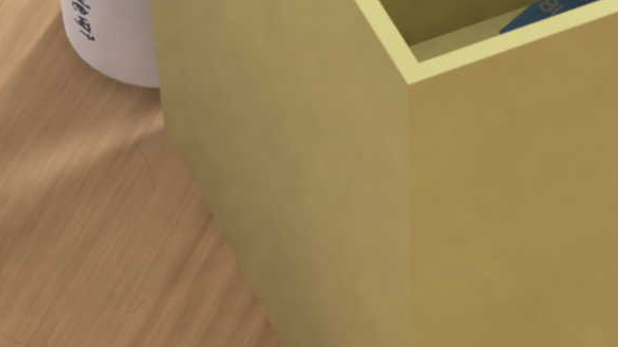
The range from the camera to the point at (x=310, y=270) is 80.1 centimeters.
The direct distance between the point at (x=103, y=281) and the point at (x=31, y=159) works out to 5.9 centimeters.
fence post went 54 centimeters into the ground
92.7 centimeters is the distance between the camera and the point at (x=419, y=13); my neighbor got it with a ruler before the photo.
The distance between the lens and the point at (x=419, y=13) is 92.7 centimeters.
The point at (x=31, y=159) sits 91.4 centimeters from the camera.
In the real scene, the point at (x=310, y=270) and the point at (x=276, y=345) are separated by 7.4 centimeters, point to point.
